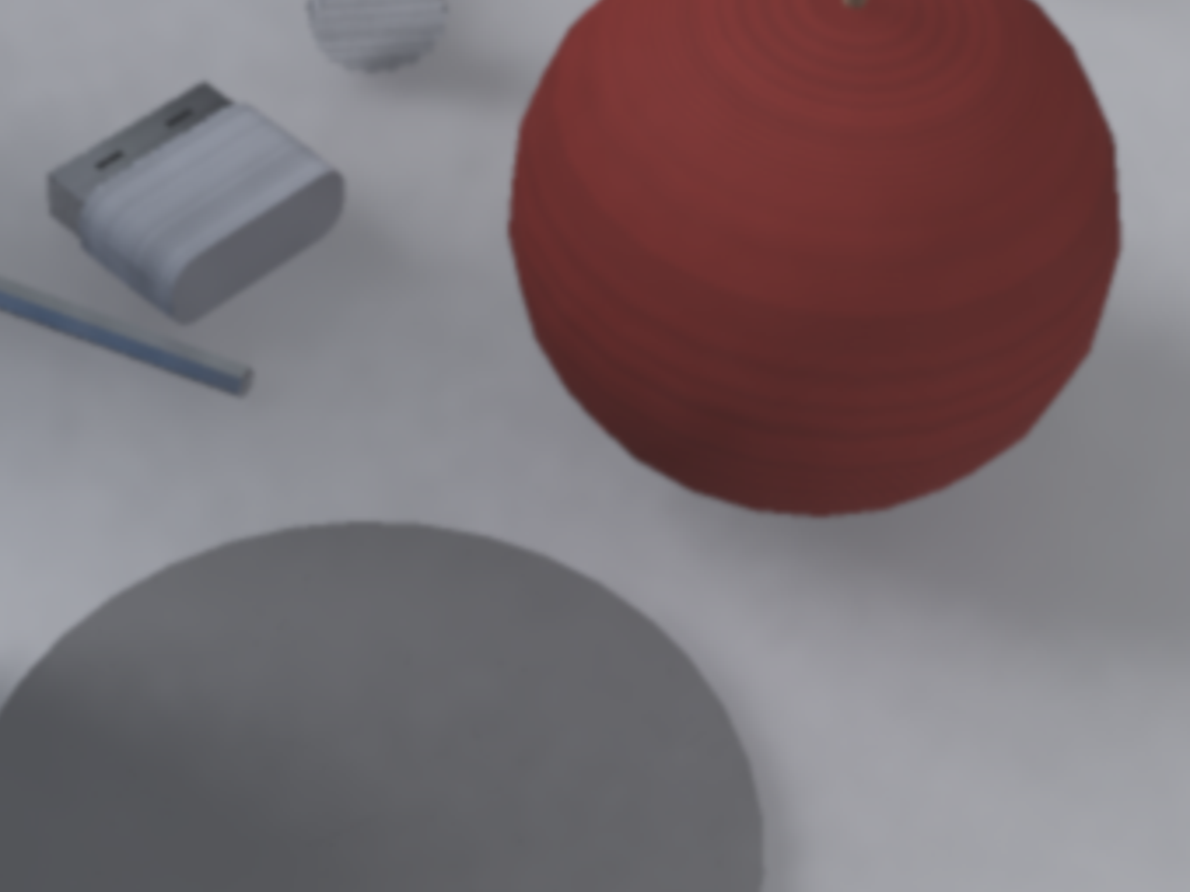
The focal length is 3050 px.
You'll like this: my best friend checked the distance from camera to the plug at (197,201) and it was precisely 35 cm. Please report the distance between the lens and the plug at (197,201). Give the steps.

Distance from the camera = 35.0 cm (your figure)
Answer: 35.0 cm
